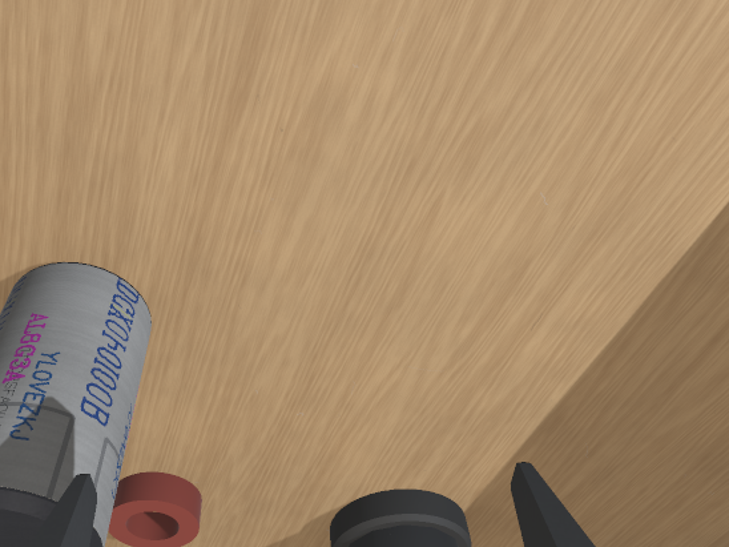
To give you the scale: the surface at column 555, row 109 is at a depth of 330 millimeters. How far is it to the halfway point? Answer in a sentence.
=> That comes to 165 millimeters.
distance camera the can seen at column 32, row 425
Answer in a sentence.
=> That's 265 millimeters.
